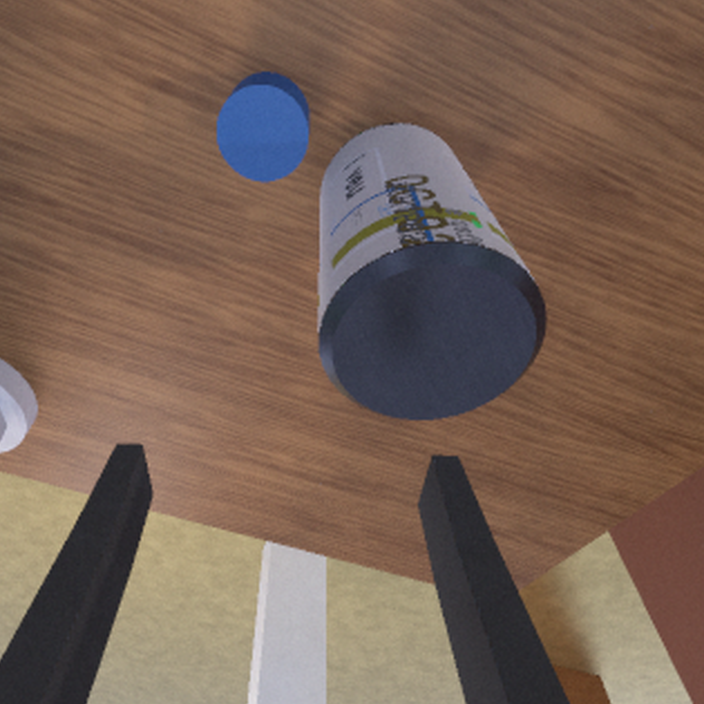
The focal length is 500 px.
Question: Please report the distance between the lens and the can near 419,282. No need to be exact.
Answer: Approx. 14cm

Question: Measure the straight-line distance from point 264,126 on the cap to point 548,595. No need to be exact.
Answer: Approx. 204cm

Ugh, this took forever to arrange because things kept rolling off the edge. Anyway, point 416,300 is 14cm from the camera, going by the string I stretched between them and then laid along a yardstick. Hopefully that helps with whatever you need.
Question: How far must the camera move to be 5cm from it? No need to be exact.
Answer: 9cm

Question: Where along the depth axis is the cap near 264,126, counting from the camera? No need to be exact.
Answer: Approx. 20cm

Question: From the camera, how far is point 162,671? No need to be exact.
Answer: Approx. 232cm

